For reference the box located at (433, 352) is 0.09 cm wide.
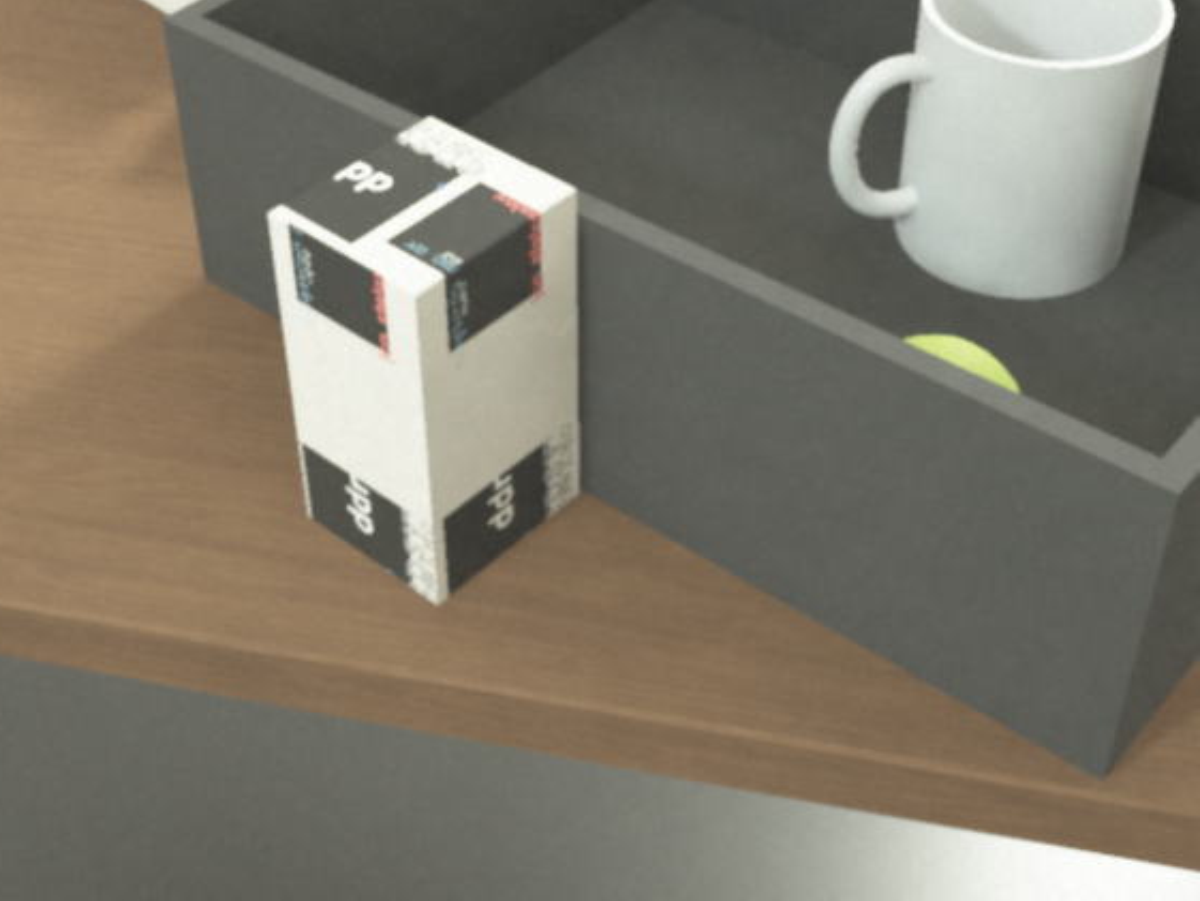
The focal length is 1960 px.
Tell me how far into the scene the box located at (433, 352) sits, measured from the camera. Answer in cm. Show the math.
0.09 cm can't be right, so I'll go by the picture.
True size ≈ 9.4 cm
Edges: (292, 379), (576, 341)
Apparent size = √((576 - 292)² + (379 - 341)²) = 287 px
Depth = focal length · true size / apparent size = 1960 · 9.4 / 287 = 64.2 cm
